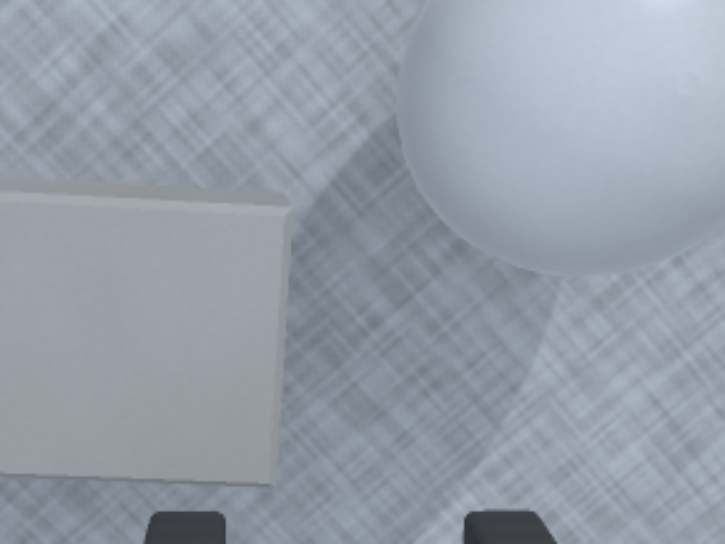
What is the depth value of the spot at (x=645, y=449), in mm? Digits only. 129
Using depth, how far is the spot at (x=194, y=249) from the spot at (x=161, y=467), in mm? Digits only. 28
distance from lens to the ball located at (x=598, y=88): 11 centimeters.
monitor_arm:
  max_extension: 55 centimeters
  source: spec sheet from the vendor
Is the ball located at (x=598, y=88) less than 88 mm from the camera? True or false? False
